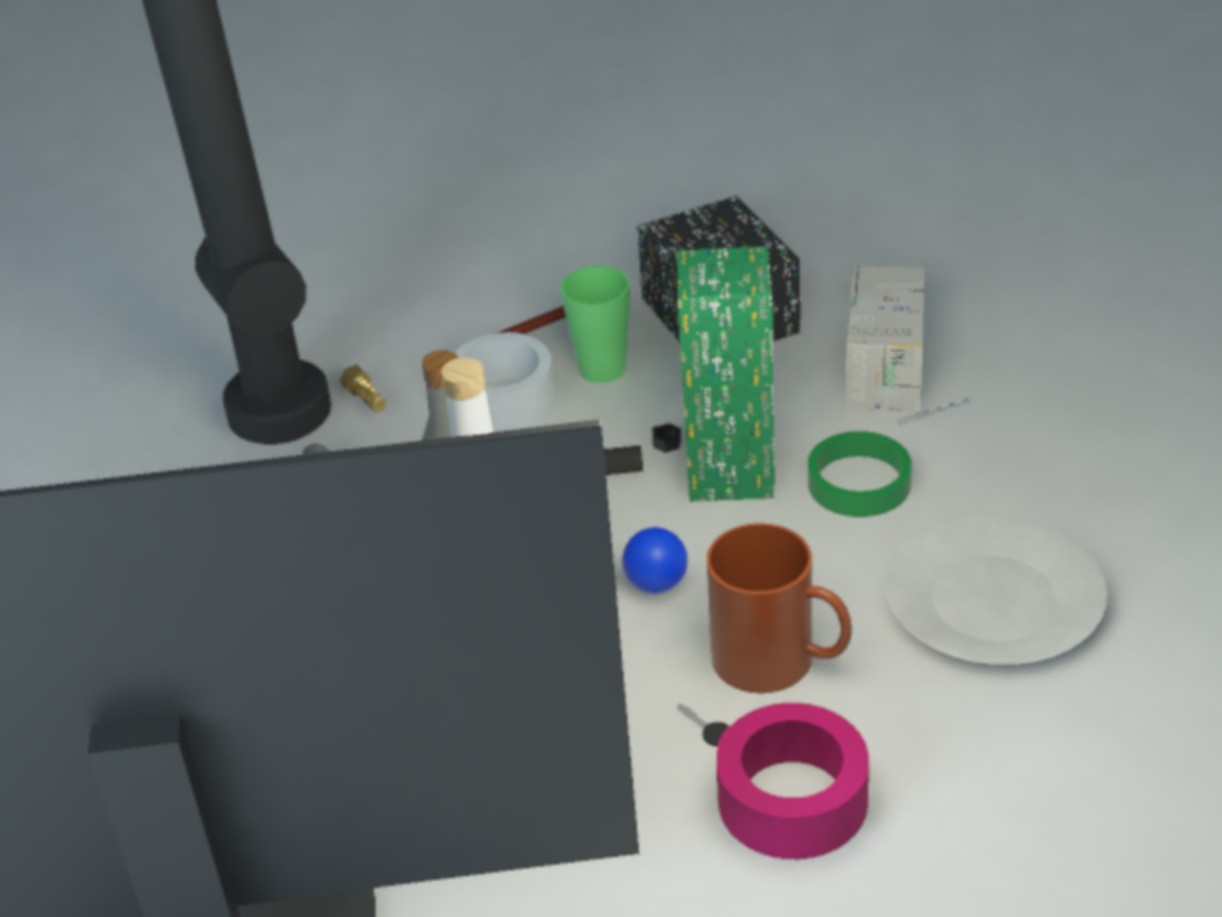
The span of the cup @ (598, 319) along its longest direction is 0.11 m.
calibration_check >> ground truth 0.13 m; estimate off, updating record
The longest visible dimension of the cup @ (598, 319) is 0.13 m.
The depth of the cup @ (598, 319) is 2.19 m.
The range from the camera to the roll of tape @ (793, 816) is 1.68 m.
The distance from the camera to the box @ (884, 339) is 2.14 m.
